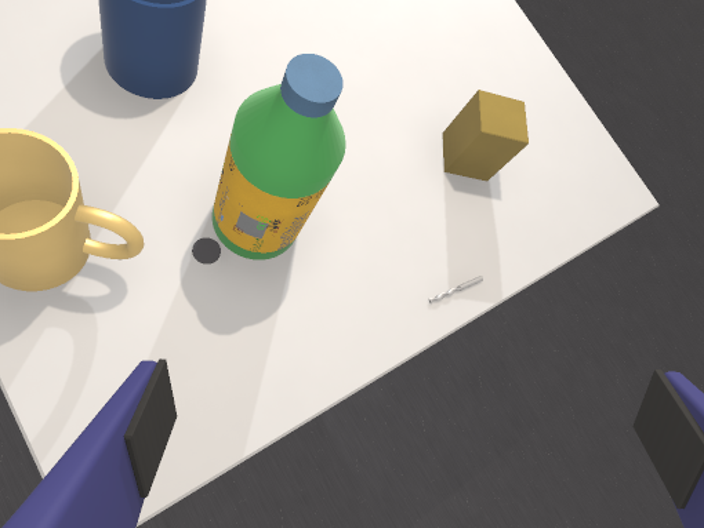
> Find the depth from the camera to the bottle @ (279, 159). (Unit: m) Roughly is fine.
0.31
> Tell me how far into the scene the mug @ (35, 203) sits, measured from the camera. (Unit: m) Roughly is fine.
0.39
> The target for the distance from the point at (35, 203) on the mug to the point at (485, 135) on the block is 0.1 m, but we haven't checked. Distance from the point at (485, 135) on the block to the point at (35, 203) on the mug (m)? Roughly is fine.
0.34
